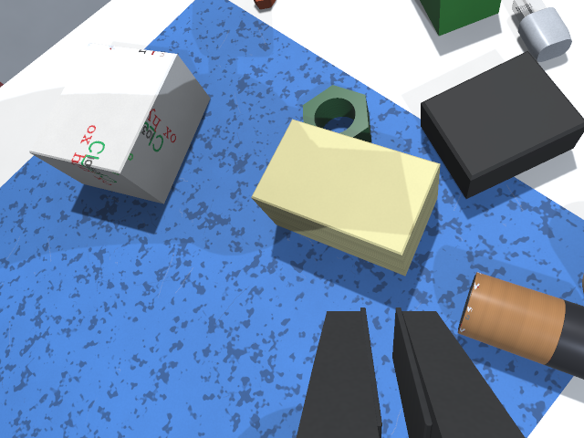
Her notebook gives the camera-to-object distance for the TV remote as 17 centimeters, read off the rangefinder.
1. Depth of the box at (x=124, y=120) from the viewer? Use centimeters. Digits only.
22.1
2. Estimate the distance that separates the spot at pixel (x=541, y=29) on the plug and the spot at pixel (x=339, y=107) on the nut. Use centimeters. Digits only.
10.5
